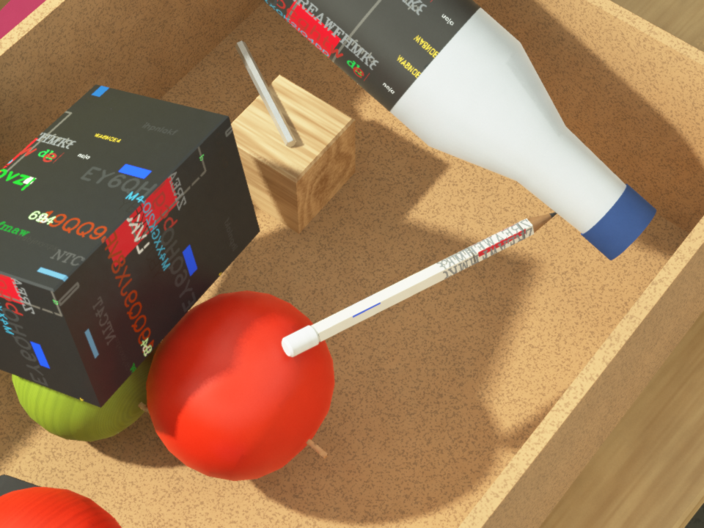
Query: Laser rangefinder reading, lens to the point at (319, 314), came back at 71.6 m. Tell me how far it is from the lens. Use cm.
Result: 71.6 m can't be right. It looks like about 71.6 cm.
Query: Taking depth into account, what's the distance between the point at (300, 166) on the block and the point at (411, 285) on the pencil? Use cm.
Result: 11.1 cm
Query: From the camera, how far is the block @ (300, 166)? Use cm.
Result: 70.4 cm
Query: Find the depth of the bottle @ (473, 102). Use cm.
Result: 62 cm
